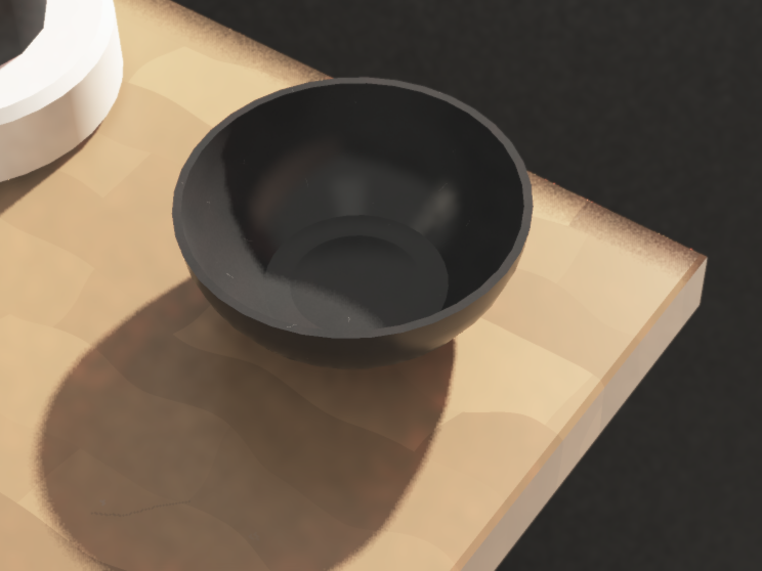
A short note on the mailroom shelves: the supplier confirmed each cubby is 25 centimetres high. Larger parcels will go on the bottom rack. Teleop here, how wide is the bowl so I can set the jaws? 11.5 centimetres
